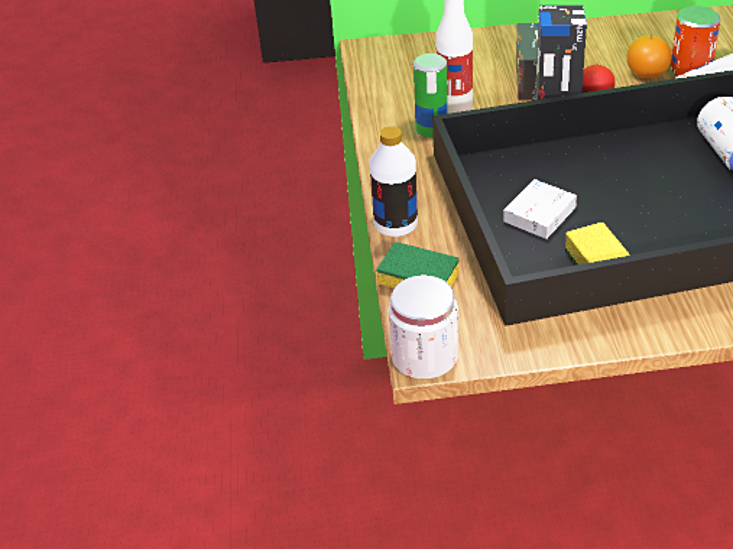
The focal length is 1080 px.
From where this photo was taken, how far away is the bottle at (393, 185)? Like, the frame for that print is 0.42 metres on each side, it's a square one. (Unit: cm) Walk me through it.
Physical size ≈ 6.3 cm
Opposite edges: (370, 181), (415, 179)
Apparent size = √((415 - 370)² + (181 - 179)²) = 45 px
Distance from the camera = focal length · physical size / apparent size = 1080 · 6.3 / 45 = 151.2 cm
